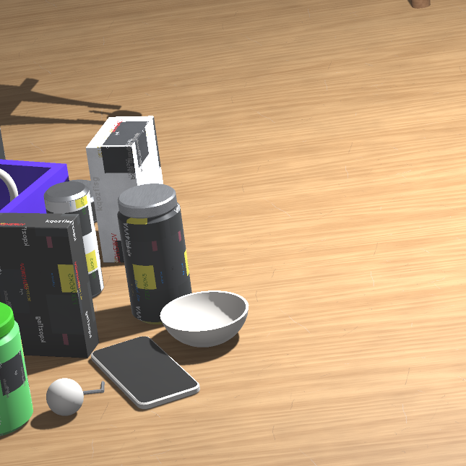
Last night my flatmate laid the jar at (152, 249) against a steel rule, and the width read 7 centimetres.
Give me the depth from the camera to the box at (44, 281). 241 centimetres
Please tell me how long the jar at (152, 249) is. 14 centimetres
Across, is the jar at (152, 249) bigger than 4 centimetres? yes
